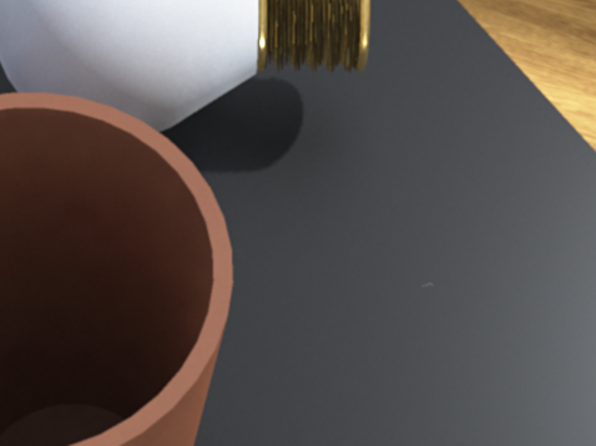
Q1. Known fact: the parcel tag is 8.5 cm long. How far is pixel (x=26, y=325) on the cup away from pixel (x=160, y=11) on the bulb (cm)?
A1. Just about 7.7 cm.

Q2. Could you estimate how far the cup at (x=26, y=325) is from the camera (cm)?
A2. Approximately 29.9 cm.

